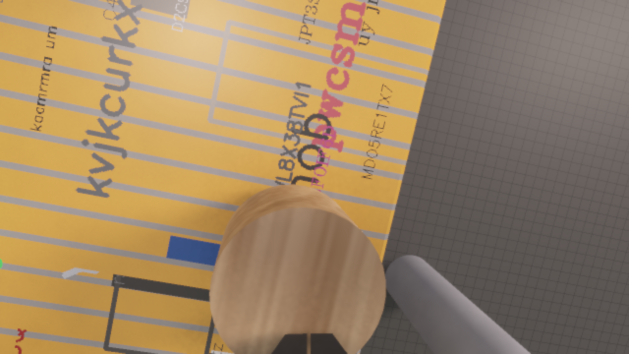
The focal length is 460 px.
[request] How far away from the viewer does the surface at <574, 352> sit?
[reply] 92.1 cm
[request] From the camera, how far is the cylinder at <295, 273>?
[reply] 14 cm
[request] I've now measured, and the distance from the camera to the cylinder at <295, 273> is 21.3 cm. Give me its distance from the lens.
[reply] 21.3 cm
